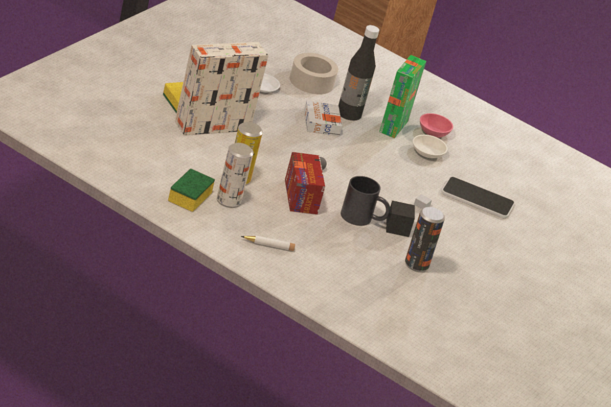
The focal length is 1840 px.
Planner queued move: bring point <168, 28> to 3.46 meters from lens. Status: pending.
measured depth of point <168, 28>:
4.45 meters
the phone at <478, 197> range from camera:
4.12 meters
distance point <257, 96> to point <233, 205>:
0.33 meters
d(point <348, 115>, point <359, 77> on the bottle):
0.1 meters
